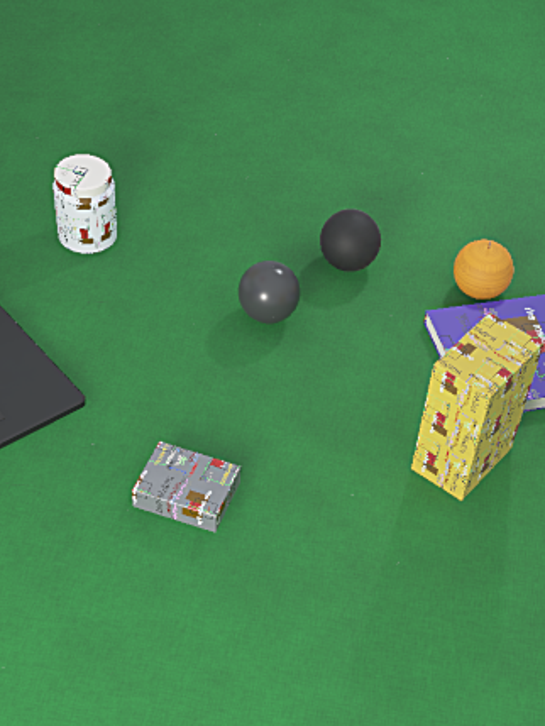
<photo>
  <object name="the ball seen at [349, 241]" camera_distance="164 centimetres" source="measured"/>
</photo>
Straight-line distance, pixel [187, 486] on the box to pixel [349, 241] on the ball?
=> 43 centimetres
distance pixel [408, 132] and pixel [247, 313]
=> 49 centimetres
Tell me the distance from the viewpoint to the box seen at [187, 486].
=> 139 centimetres
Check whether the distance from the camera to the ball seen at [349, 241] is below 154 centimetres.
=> No
